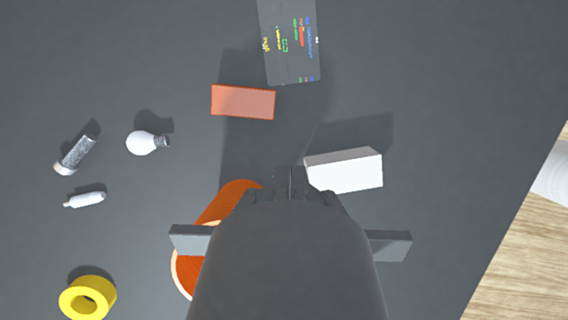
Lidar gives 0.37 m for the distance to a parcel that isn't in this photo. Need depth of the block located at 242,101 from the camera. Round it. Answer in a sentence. It's roughly 0.23 m from the lens.
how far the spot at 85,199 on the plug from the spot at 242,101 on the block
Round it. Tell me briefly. About 0.2 m apart.
